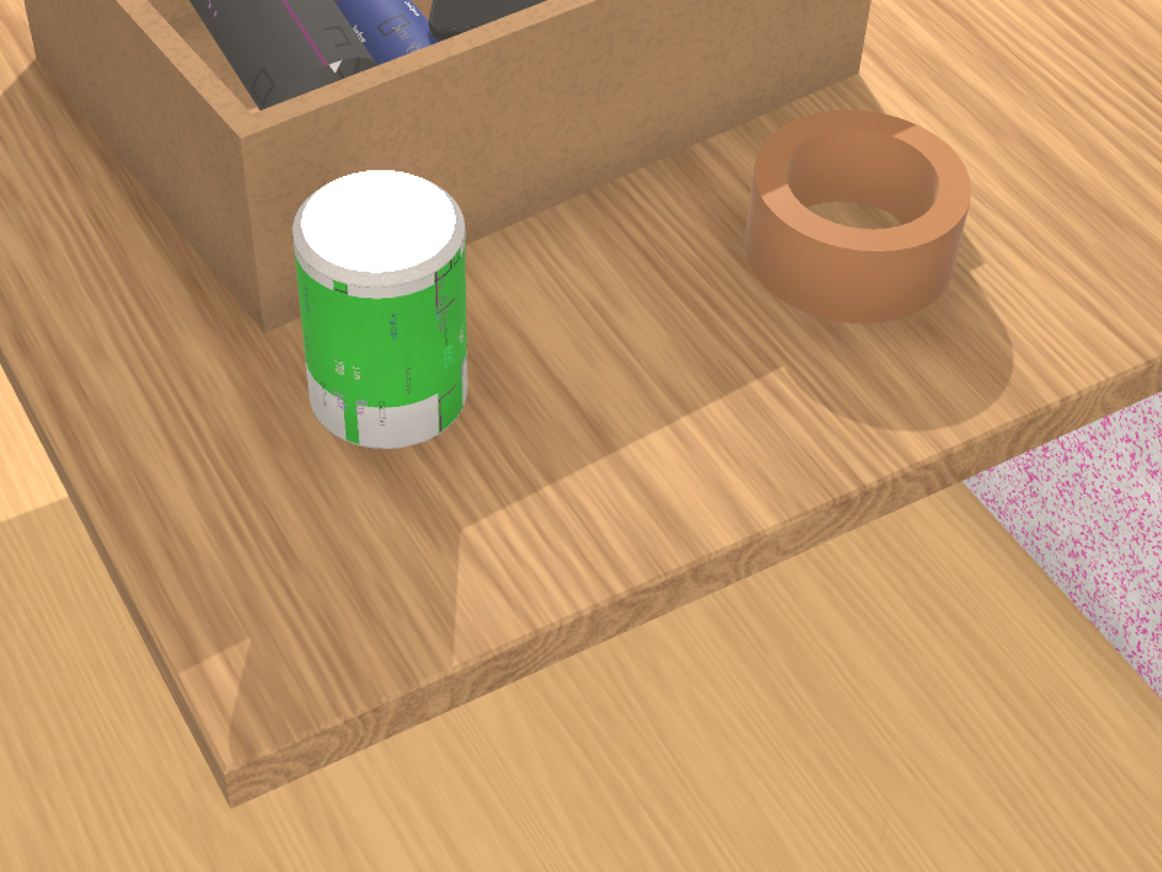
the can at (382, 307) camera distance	822 millimeters
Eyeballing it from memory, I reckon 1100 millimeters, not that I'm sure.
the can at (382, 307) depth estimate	822 millimeters
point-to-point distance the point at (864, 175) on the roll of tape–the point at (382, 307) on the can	307 millimeters
